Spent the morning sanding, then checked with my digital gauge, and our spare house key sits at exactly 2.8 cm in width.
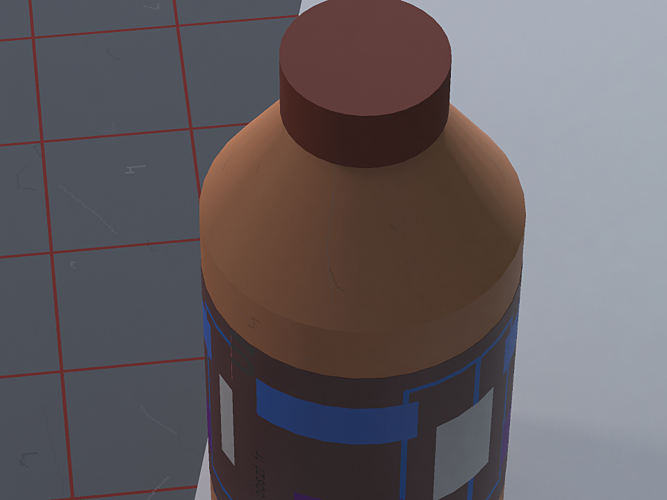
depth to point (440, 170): 52.8 cm
